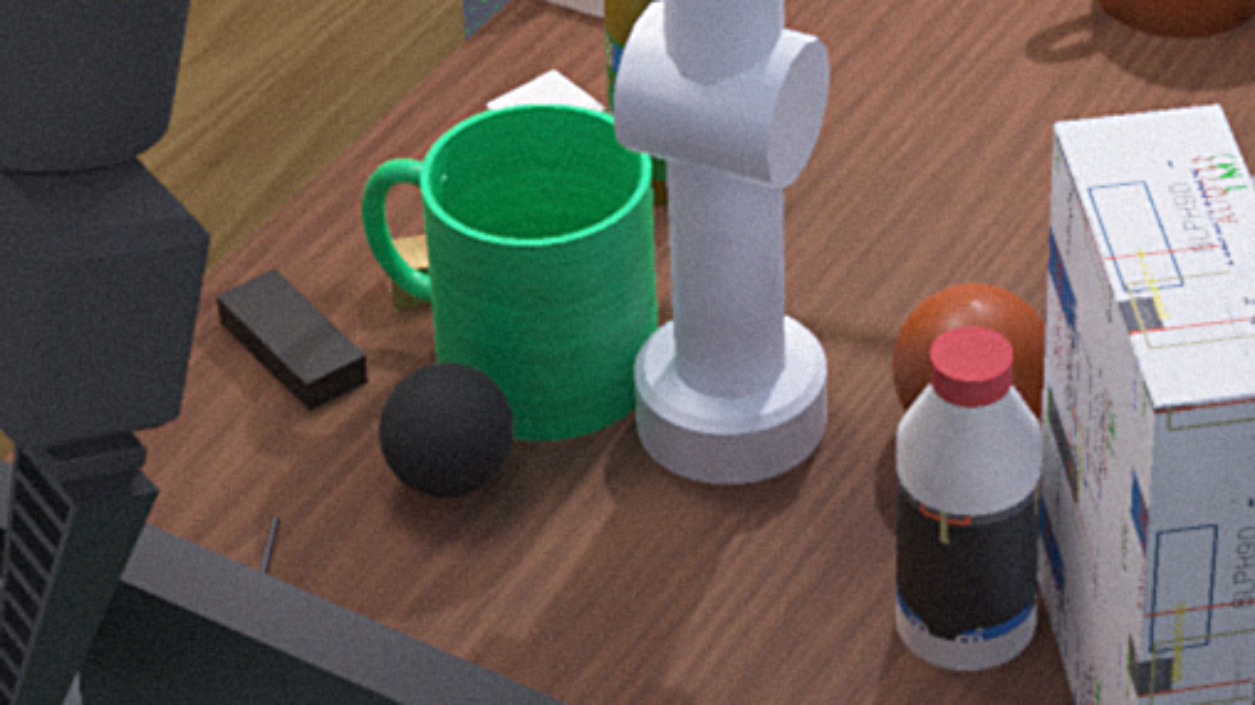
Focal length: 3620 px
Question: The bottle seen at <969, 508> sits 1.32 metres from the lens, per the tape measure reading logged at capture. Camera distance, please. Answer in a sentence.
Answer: It's 1.32 metres away.

